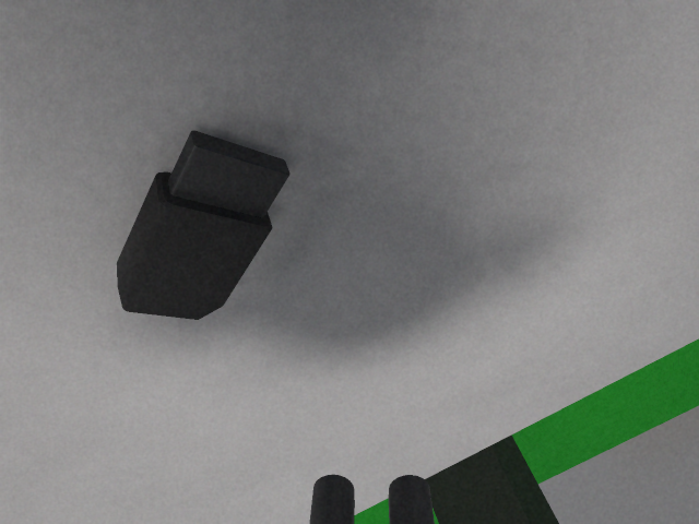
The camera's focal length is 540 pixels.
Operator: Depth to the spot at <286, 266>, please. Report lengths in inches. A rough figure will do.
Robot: 5 inches.
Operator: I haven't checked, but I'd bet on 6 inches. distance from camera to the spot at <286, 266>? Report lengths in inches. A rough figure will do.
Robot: 5 inches.
